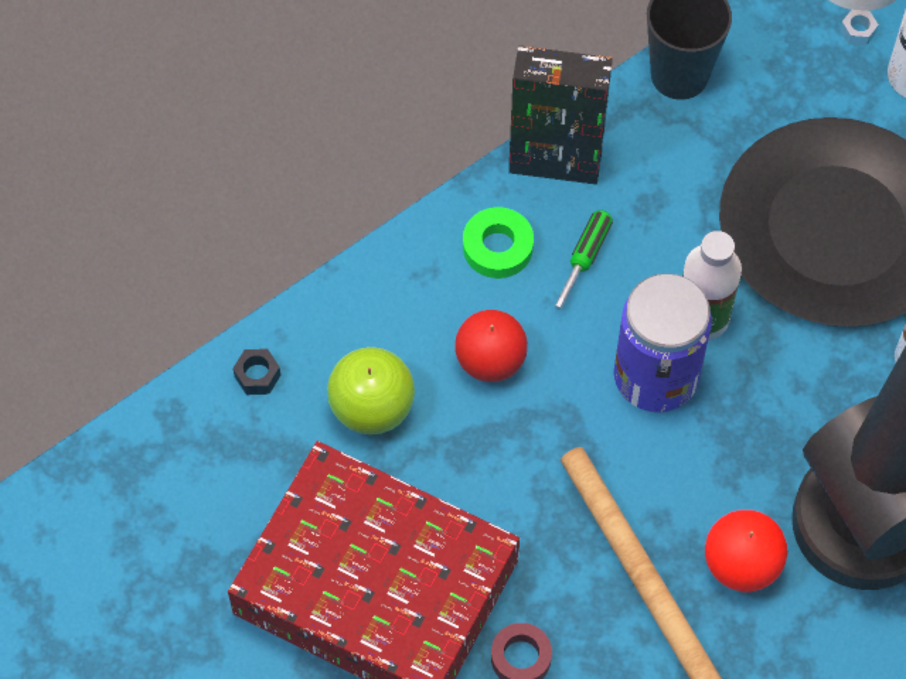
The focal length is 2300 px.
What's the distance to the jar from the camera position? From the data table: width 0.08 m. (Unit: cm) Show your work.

Real span: about 8.0 cm, as given
Edges: (619, 334), (705, 351)
Span in the image = sqrt((705 - 619)^2 + (351 - 334)^2) = 88 px
Depth = focal length * real span / span in the image = 2300 * 8.0 / 88 = 209.1 cm
